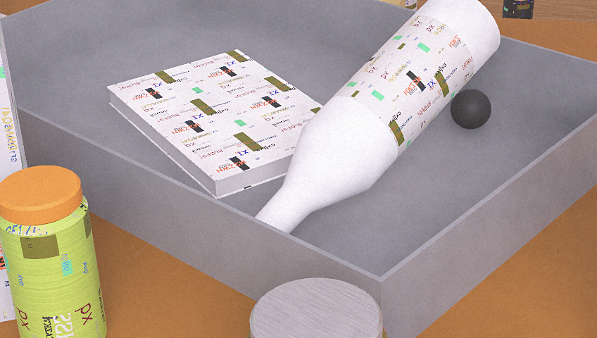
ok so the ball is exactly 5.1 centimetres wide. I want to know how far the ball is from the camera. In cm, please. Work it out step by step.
Actual size ≈ 5.1 cm (given)
Edges: (450, 109), (491, 109)
Size in pixels = 491 - 450 = 41 px
Focal length ≈ 1060 px
Depth = focal length · actual size / size in pixels = 1060 · 5.1 / 41 = 131.9 cm
